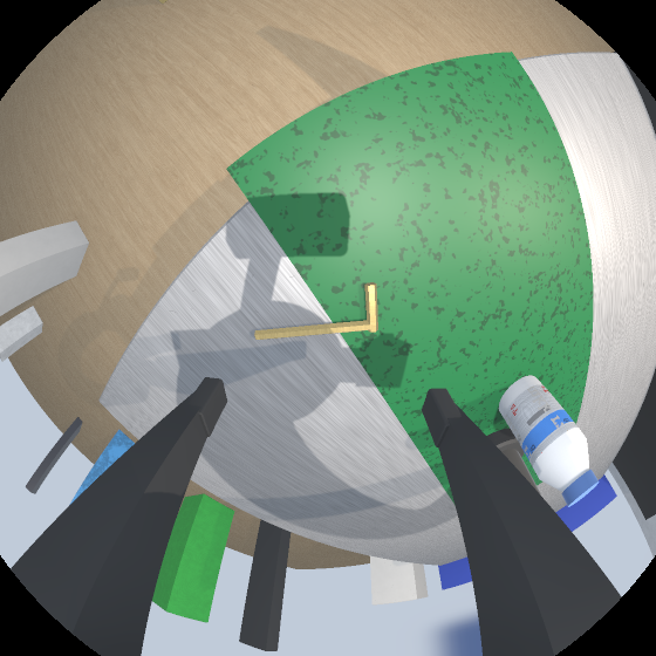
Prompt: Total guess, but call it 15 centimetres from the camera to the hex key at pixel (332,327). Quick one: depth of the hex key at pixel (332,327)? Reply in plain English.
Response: The hex key at pixel (332,327) sits 15.5 centimetres from the camera.

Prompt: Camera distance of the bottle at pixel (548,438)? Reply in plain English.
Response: Along the camera's viewing axis, the bottle at pixel (548,438) is 12.1 centimetres out.

